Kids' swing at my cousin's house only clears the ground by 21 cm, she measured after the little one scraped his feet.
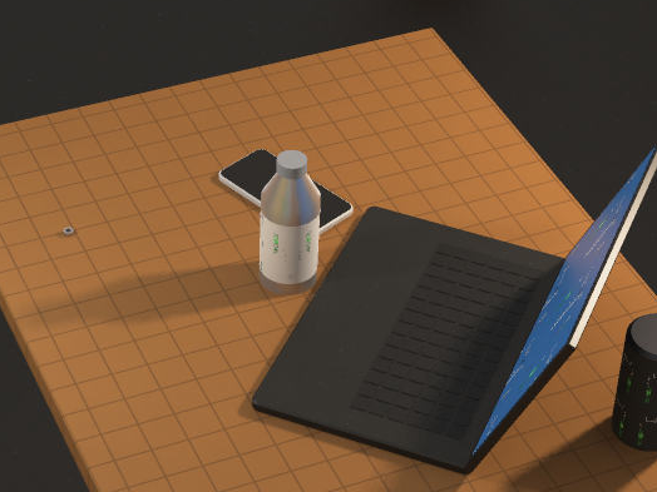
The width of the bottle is 6 cm.
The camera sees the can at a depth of 196 cm.
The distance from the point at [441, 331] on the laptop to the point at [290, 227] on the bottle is 18 cm.
